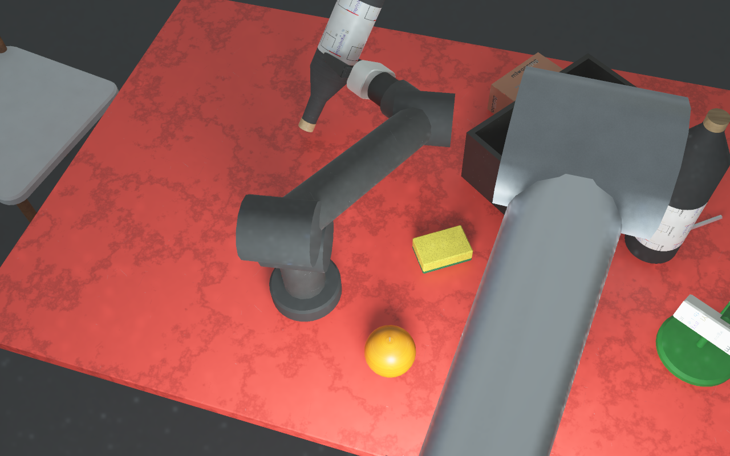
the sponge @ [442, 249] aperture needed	0.06 meters
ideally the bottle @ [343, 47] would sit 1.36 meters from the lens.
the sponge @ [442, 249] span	0.09 meters
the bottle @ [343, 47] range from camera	1.26 meters
